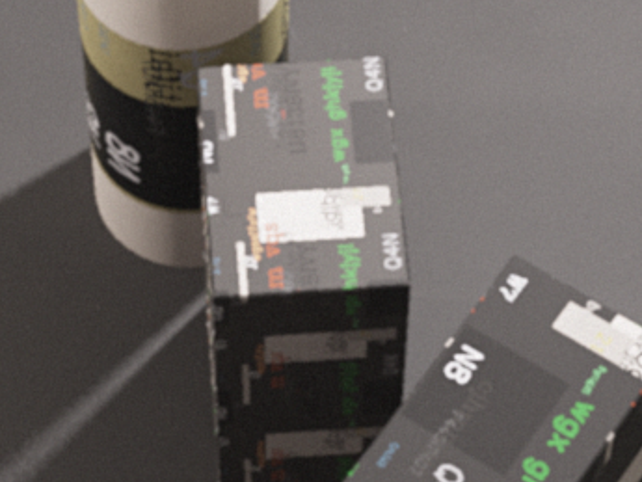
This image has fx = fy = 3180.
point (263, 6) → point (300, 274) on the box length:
11 cm.
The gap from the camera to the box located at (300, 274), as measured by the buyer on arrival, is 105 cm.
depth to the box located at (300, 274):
105 cm.
